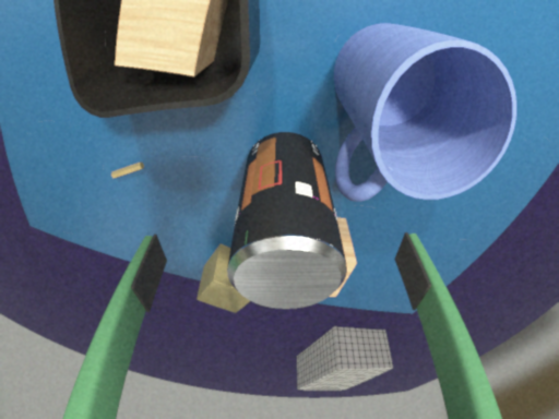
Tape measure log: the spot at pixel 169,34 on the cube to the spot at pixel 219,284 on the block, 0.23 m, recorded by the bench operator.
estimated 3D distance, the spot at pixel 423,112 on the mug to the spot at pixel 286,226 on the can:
0.16 m
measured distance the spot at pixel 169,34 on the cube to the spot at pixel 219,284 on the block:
0.23 m
